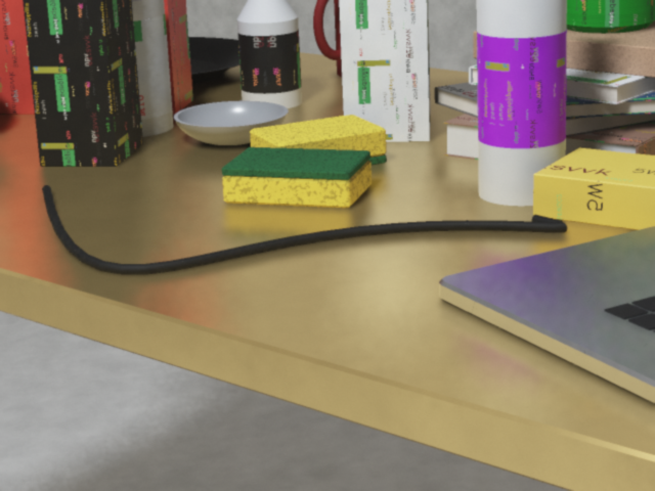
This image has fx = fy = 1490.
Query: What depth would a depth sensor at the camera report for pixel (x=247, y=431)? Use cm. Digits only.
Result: 232.7
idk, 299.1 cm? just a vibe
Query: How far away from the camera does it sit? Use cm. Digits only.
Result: 232.7
